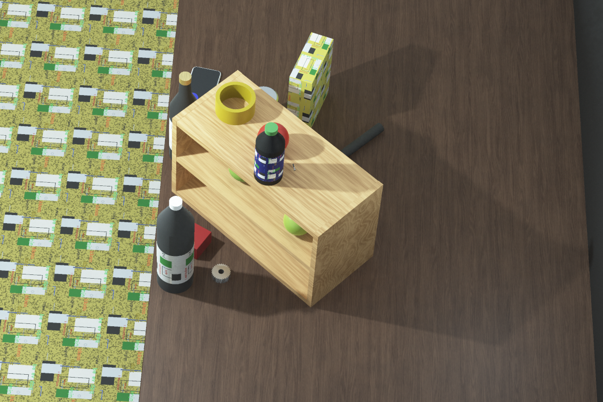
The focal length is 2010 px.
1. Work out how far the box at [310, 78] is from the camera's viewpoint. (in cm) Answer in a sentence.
Relative to the camera, the box at [310, 78] sits at a depth of 497 centimeters.
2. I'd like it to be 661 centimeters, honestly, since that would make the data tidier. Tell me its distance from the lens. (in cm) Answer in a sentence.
The distance from the camera to the box at [310, 78] is 497 centimeters.
